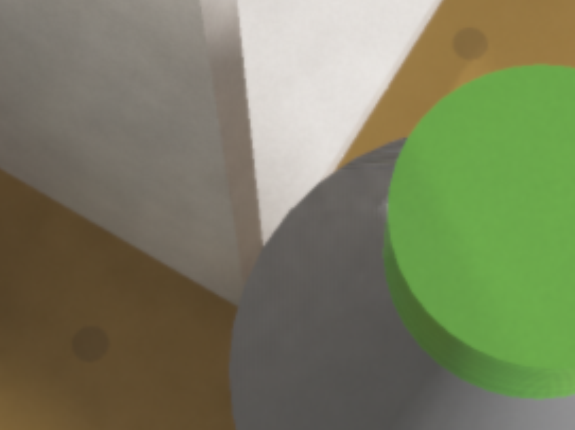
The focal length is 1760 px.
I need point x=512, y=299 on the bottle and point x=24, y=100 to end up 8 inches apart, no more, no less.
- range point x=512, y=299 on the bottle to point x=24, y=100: 7 inches
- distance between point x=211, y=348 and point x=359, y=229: 7 inches
